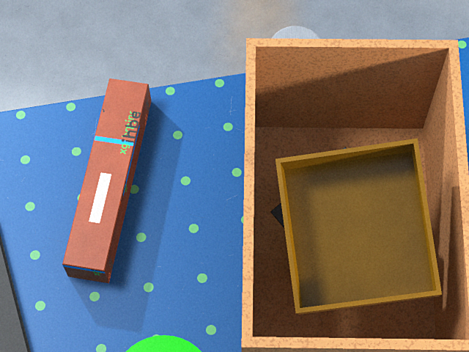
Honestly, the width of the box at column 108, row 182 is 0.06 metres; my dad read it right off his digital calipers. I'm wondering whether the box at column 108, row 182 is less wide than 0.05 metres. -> nope
